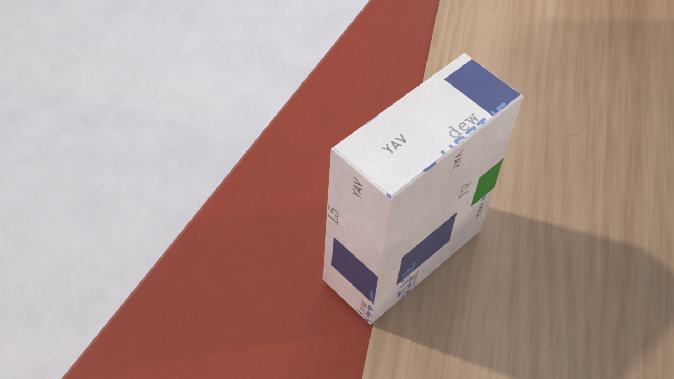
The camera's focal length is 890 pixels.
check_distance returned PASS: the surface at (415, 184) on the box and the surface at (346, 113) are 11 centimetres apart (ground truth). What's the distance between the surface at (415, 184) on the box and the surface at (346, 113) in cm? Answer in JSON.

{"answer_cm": 11}

